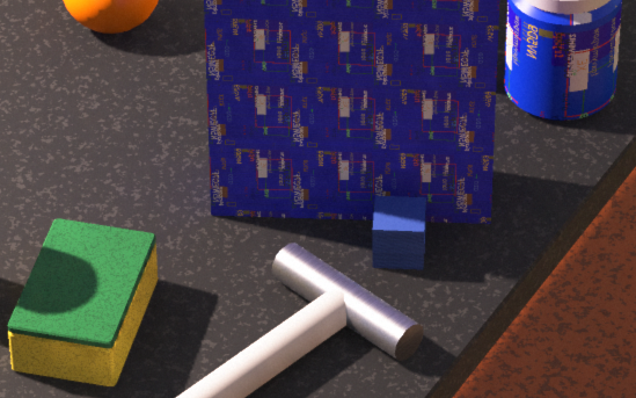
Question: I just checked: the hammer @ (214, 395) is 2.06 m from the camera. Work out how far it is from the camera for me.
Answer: 2.06 m.

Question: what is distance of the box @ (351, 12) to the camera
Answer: 2.1 m.

